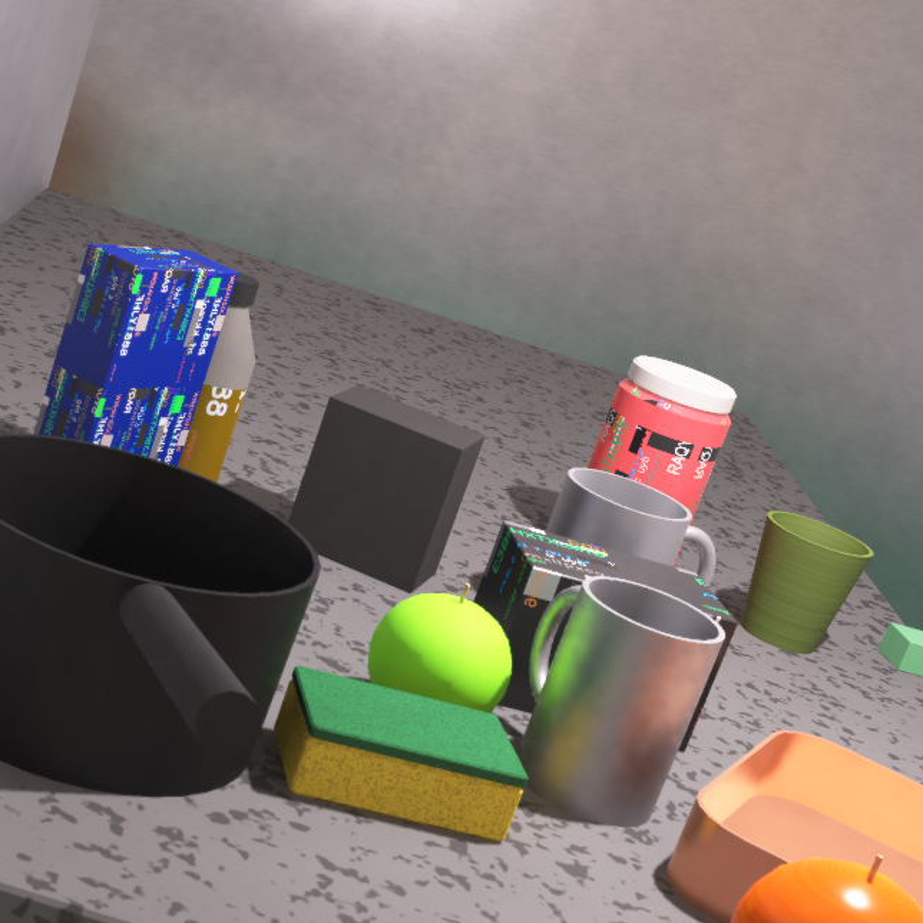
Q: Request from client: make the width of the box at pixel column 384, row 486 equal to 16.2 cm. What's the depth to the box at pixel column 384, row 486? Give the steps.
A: Actual span ~ 9.5 cm
Edges: (308, 461), (456, 515)
Span in the image = sqrt((456 - 308)**2 + (515 - 461)**2) = 158 px
Focal length ~ 1980 px
Distance from the camera = focal length * actual span / span in the image = 1980 * 9.5 / 158 = 119.1 cm
